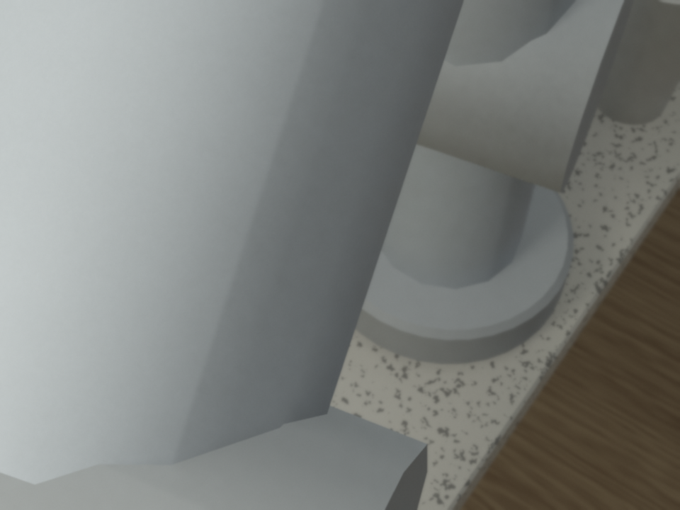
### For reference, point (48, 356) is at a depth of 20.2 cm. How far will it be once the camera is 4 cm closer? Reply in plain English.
That comes to 16.2 cm.

